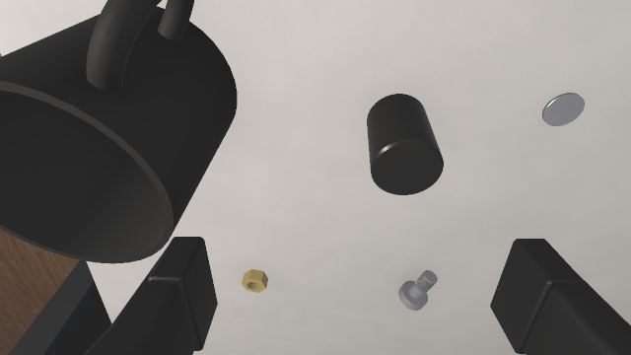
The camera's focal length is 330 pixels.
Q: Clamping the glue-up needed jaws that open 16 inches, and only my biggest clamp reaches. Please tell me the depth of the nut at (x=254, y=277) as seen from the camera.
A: roughly 11.2 inches
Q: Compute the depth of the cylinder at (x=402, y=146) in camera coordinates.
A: roughly 5.6 inches
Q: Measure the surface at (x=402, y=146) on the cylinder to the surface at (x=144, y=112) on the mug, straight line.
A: roughly 4 inches
